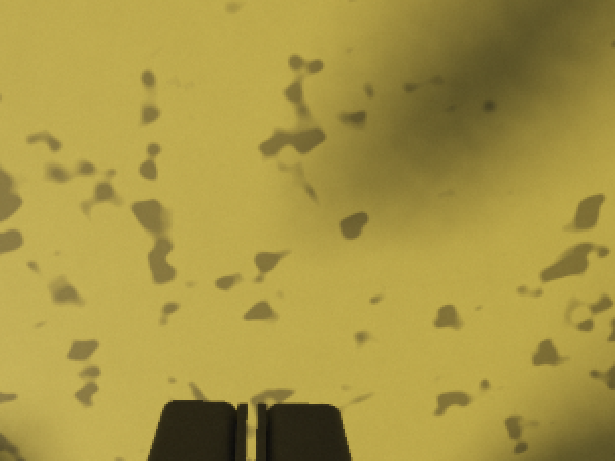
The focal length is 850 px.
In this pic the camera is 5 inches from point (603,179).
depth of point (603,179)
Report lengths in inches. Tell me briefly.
It's 5 inches away.
